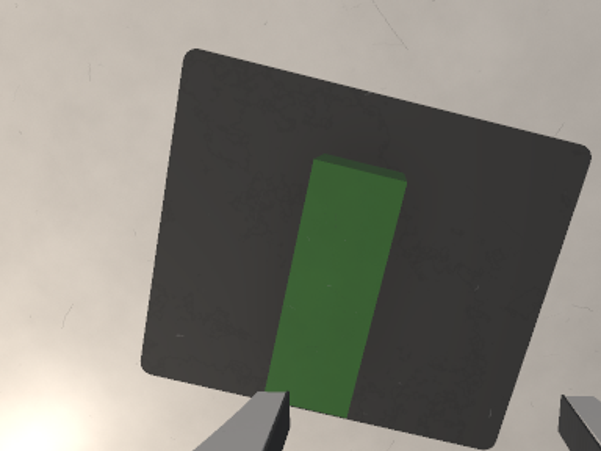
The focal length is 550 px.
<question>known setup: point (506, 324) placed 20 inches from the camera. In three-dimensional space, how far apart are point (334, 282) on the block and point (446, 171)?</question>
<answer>Roughly 5.9 inches</answer>
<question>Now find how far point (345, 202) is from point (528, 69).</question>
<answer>Roughly 8 inches</answer>
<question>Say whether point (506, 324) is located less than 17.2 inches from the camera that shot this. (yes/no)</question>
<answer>No</answer>
